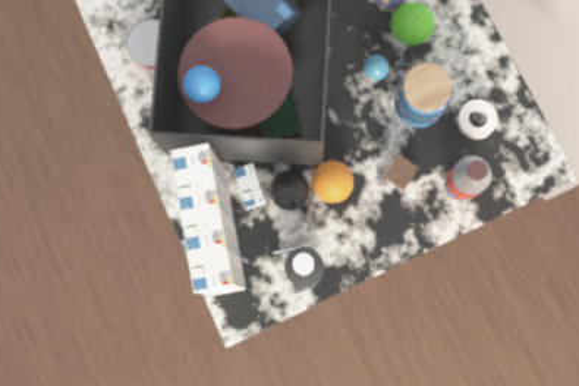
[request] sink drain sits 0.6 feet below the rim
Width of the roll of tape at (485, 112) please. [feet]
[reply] 0.2 feet wide.
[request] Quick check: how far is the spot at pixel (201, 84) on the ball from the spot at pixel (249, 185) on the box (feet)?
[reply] About 0.7 feet.
